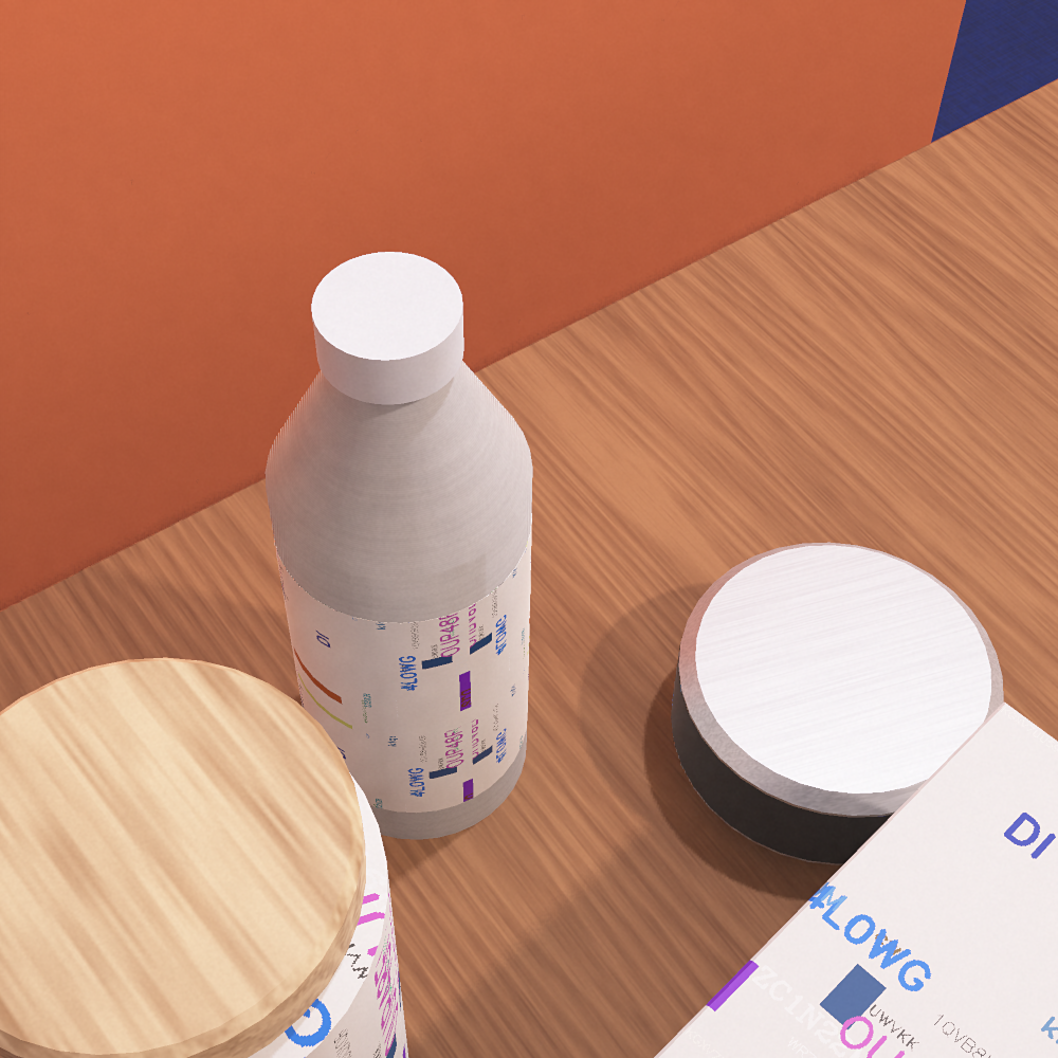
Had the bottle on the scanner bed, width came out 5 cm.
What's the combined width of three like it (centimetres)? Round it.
15 cm
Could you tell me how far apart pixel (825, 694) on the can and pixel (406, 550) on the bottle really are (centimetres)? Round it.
12 cm
